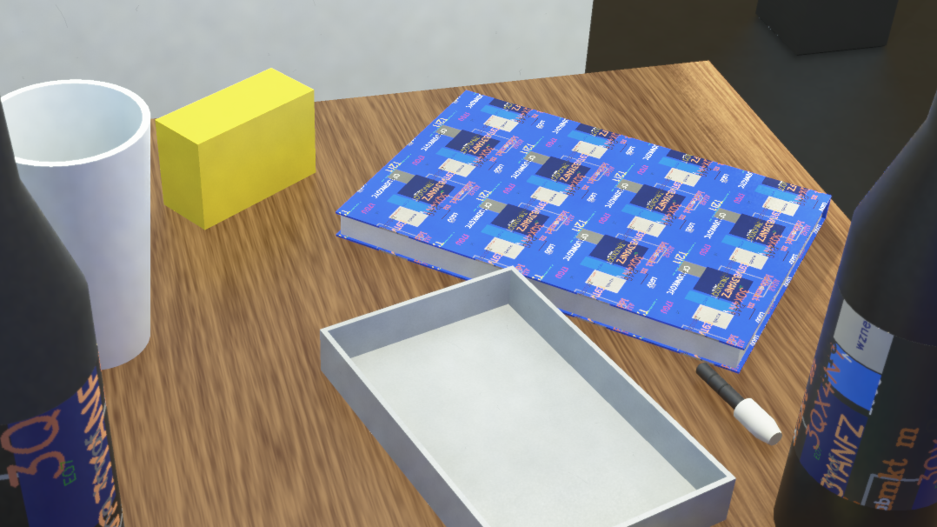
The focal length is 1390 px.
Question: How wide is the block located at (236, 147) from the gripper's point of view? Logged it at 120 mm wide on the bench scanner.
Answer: 120 mm.

